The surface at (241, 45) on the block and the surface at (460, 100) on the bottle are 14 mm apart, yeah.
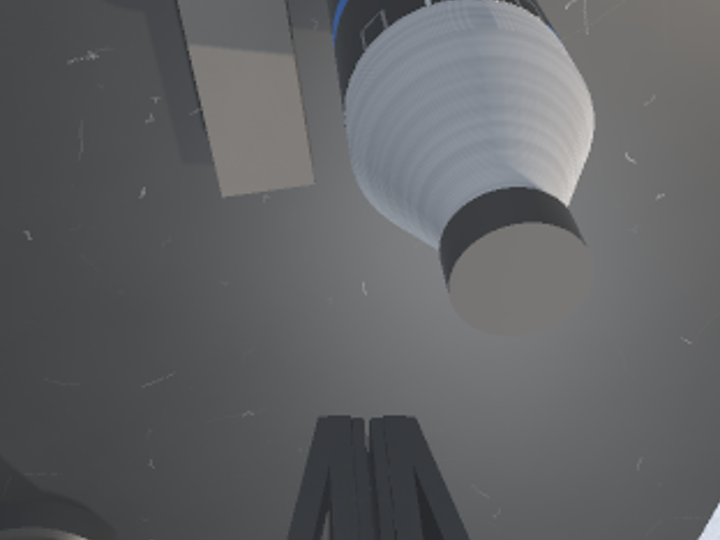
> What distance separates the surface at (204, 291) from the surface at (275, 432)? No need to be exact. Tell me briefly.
That's roughly 10 cm.
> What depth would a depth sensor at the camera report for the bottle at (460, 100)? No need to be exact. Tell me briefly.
Around 22 cm.
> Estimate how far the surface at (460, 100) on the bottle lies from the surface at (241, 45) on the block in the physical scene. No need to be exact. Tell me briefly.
It looks closer to 14 cm, so I'd double-check that 14 mm.
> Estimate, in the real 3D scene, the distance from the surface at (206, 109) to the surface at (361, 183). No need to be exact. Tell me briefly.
My estimate is 12 cm.
